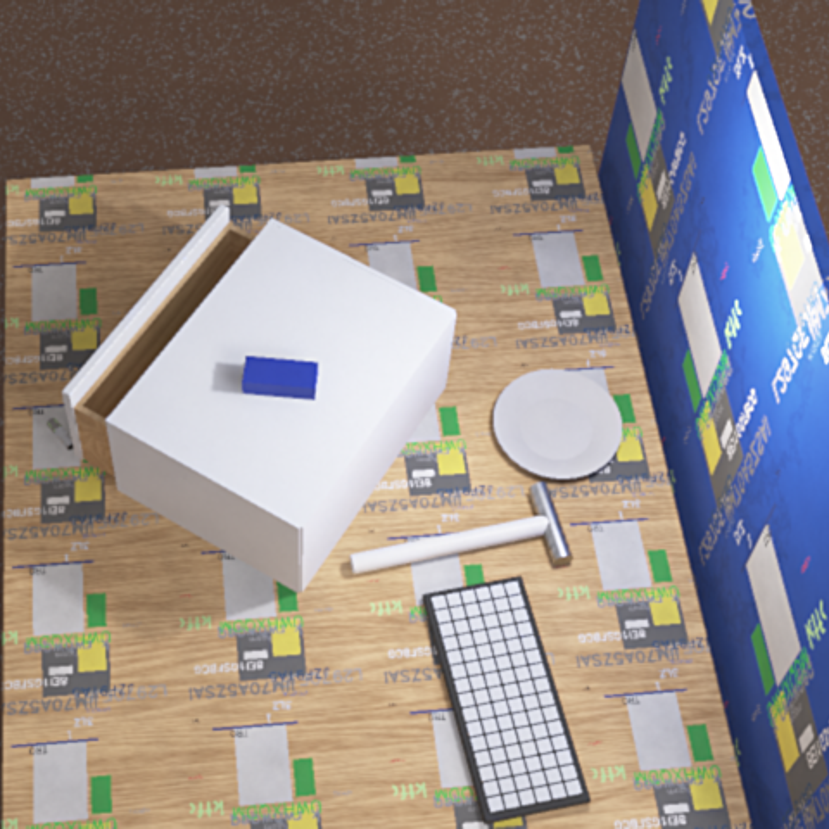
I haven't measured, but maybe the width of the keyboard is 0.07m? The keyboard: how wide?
about 0.13m
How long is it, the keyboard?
about 0.3m
